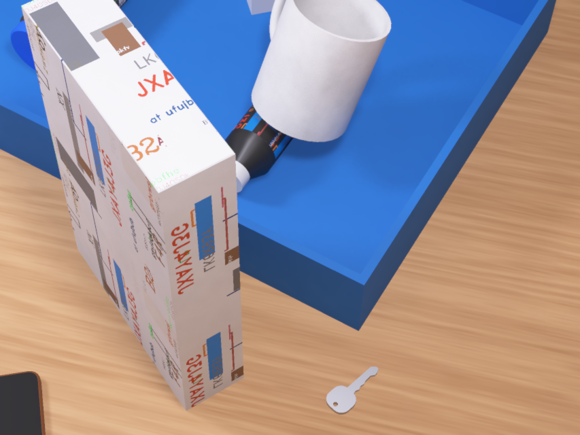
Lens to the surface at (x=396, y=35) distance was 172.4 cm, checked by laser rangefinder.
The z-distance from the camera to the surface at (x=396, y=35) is 172.4 cm.
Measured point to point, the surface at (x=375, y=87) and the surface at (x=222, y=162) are 62.9 cm apart.
